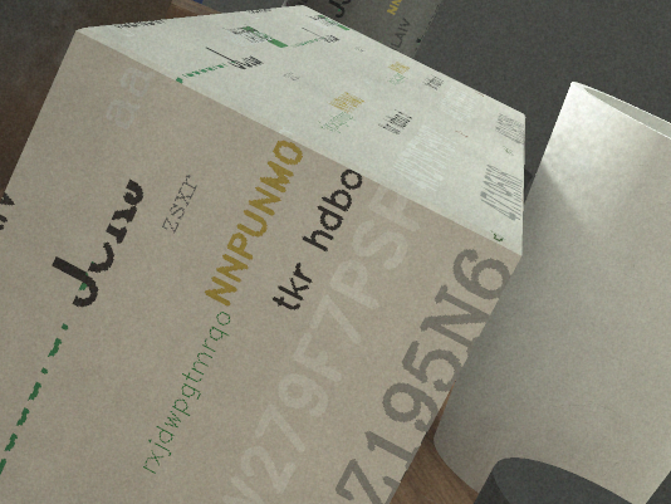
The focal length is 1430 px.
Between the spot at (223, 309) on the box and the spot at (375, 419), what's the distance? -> roughly 2.7 cm
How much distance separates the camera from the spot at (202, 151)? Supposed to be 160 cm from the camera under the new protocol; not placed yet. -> The depth is 20.6 cm.
